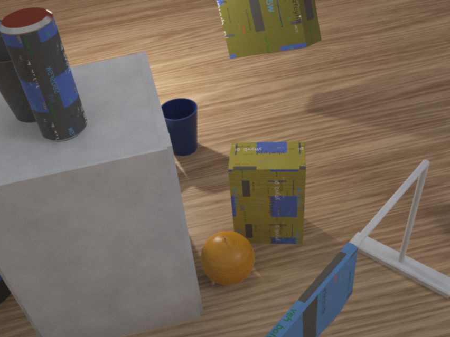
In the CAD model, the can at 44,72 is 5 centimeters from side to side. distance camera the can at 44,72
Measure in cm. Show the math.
Actual size ≈ 5.0 cm, as given
Edges: (21, 83), (69, 64)
Size in pixels = √((69 - 21)² + (83 - 64)²) = 52 px
Focal length ≈ 500 px
Depth = focal length · actual size / size in pixels = 500 · 5.0 / 52 = 48.1 cm
